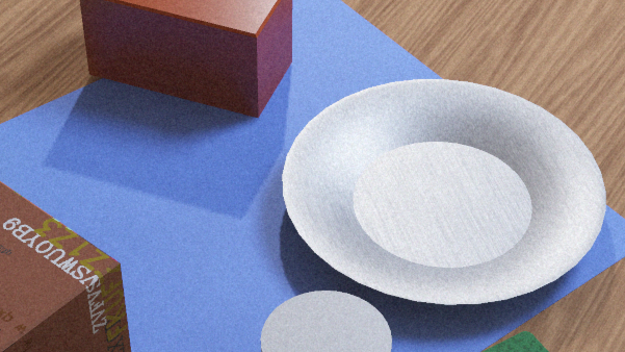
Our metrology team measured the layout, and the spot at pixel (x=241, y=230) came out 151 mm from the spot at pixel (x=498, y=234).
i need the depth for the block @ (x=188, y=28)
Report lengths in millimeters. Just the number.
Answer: 875
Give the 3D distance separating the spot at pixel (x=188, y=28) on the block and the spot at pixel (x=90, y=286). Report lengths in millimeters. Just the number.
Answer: 448
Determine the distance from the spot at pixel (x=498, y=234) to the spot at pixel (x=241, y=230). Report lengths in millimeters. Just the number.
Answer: 151
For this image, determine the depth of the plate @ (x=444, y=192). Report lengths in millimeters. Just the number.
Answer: 852
